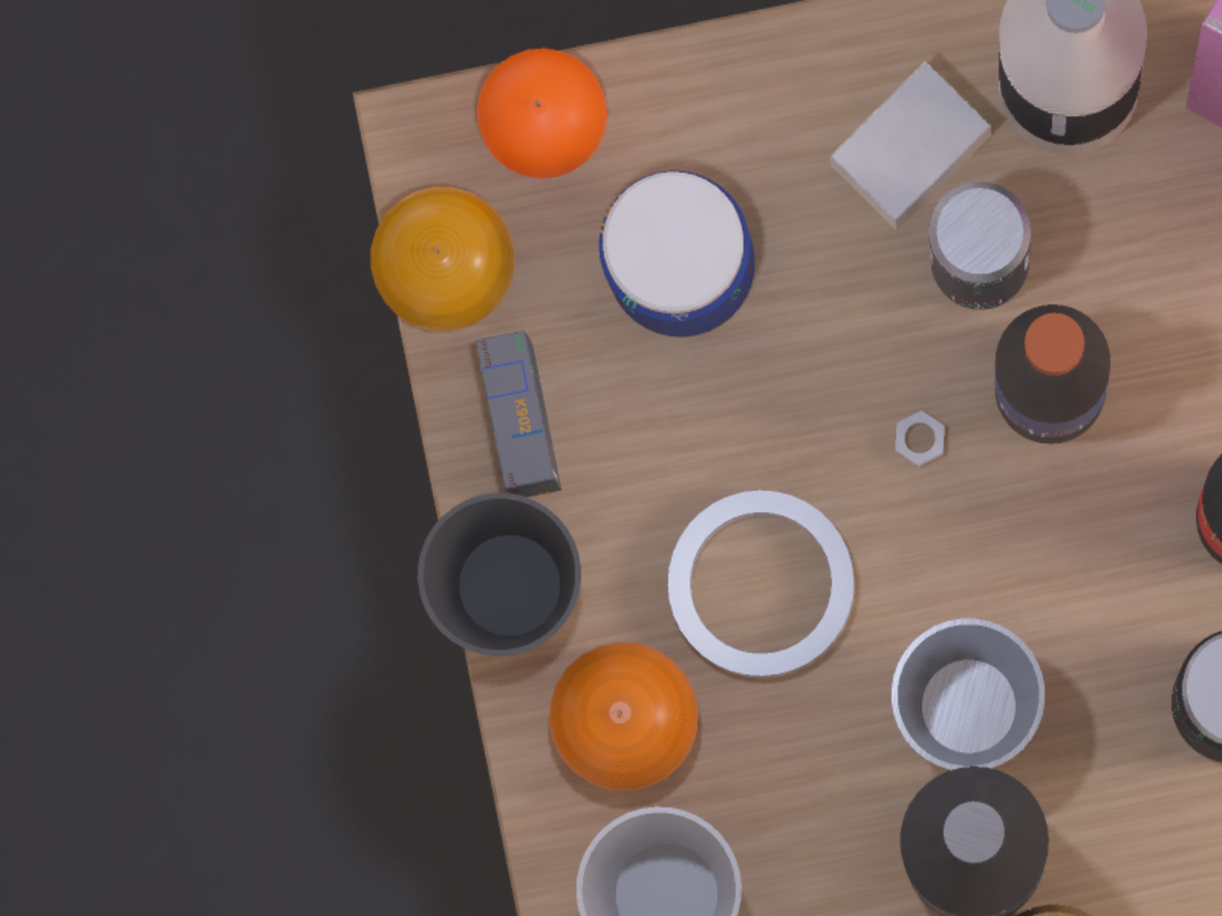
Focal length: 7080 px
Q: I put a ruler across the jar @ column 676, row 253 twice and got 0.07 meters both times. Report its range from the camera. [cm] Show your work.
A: True size = 7.0 cm (from the question)
Opposite edges: (610, 287), (744, 220)
Size in the image = sqrt((744 - 610)^2 + (287 - 220)^2) = 150 px
Distance = focal length * true size / size in the image = 7080 * 7.0 / 150 = 330.4 cm
